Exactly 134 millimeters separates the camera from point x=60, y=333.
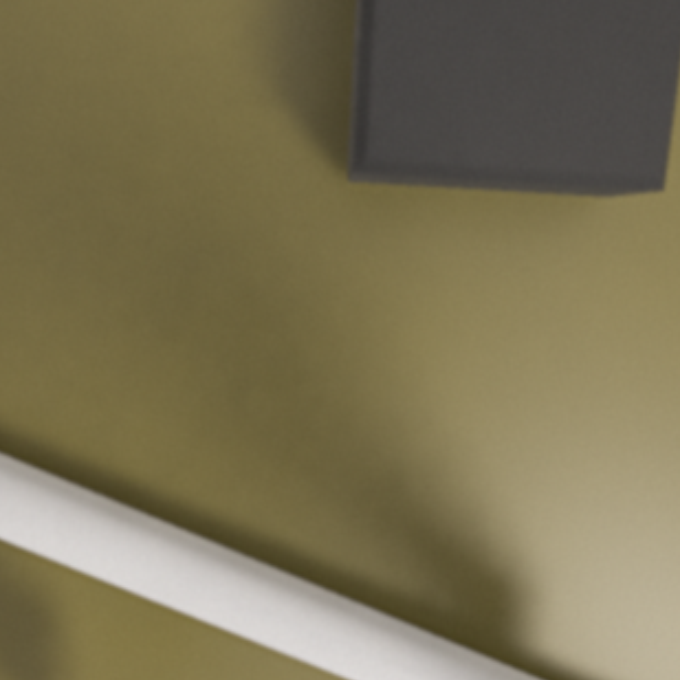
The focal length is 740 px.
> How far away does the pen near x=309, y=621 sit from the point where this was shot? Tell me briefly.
It's 130 millimeters away.
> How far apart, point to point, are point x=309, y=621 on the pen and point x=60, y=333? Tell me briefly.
It comes to 68 millimeters.
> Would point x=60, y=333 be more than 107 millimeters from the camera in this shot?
yes
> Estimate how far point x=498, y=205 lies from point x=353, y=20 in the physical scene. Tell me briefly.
Straight line: 40 millimeters.
